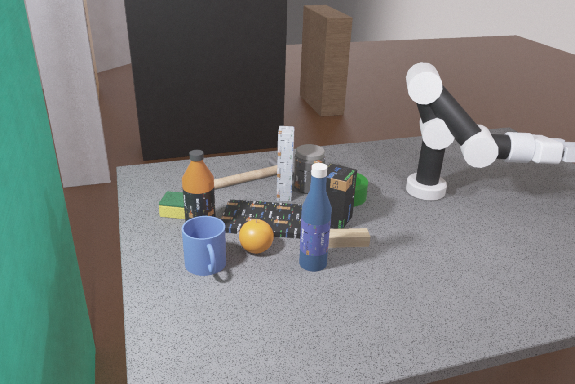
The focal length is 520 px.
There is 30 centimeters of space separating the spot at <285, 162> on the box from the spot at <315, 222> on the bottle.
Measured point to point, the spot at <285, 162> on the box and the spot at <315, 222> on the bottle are 30 centimeters apart.
